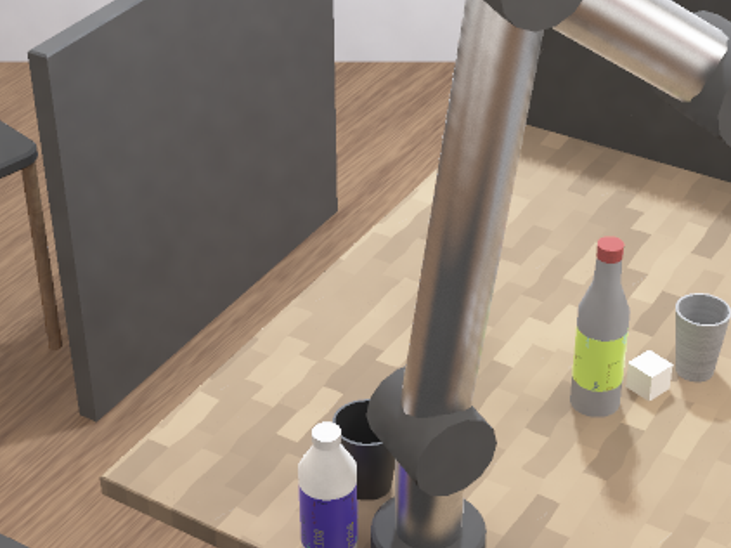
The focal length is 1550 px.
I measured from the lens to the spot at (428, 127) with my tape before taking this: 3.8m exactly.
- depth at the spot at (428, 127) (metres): 3.8
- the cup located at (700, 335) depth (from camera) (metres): 1.86
